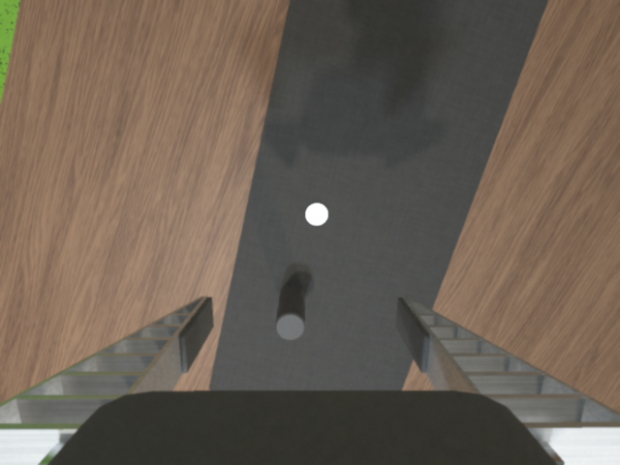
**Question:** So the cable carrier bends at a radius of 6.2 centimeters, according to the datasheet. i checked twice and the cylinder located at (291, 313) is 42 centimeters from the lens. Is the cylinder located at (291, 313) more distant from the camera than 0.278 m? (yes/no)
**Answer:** yes

